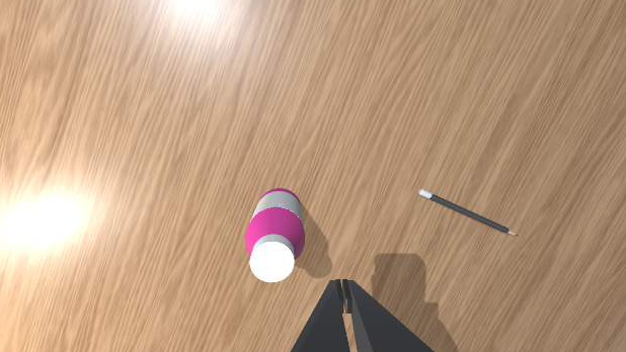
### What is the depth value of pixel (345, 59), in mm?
288

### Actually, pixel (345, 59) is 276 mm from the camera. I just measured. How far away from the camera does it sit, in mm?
276

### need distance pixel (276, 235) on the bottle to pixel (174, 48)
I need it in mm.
206

